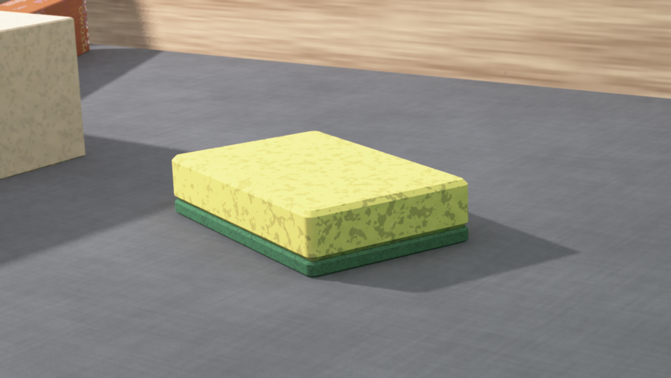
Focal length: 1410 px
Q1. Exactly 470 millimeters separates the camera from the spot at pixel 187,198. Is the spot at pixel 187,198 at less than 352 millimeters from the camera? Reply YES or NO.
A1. NO

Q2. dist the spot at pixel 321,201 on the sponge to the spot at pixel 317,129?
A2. 186 millimeters

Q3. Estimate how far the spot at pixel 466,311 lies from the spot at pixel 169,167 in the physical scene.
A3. 197 millimeters

